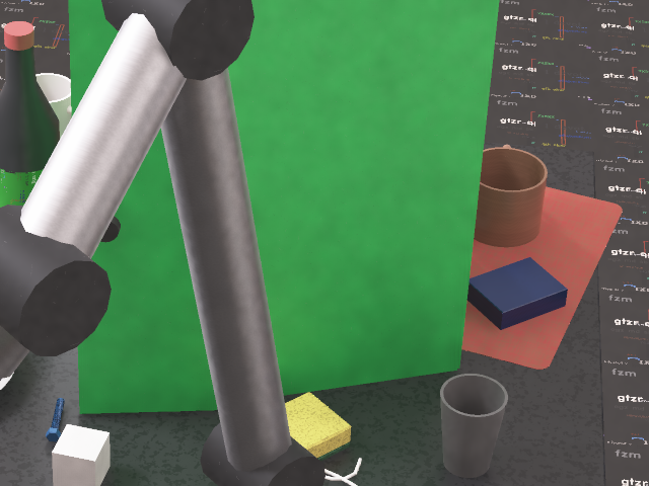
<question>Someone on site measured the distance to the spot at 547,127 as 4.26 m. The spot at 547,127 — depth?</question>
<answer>4.26 m</answer>
